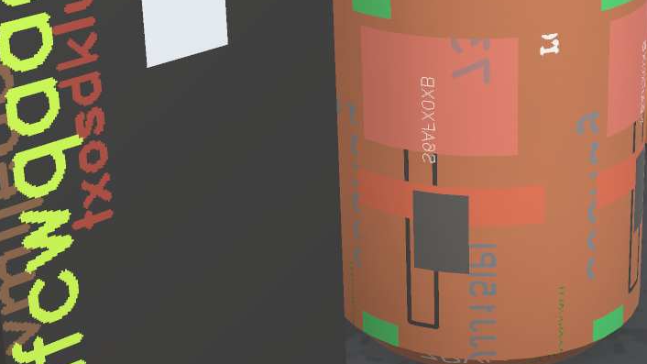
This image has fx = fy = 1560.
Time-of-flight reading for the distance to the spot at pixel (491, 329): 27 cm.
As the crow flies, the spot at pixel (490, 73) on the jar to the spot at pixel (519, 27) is 1 cm.
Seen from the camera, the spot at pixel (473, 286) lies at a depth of 27 cm.
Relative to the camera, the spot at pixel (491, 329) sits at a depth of 27 cm.
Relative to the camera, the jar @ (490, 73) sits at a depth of 25 cm.
